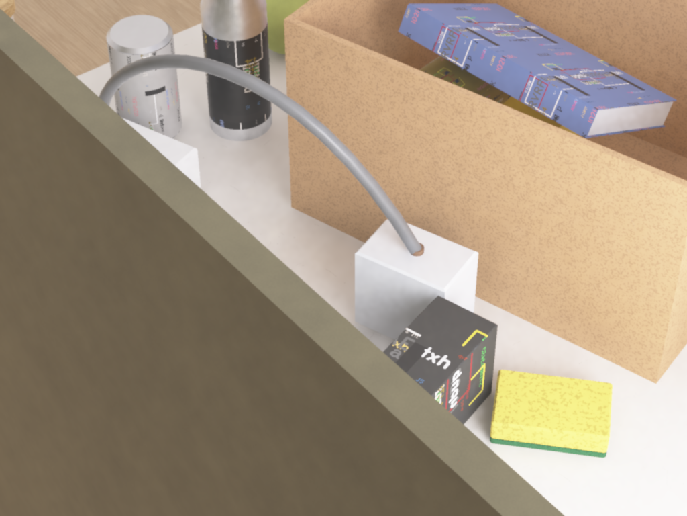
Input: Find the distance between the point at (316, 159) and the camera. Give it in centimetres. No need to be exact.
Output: 139 cm.
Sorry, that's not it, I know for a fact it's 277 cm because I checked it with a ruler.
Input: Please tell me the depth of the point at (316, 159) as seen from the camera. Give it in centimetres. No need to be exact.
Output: 277 cm.
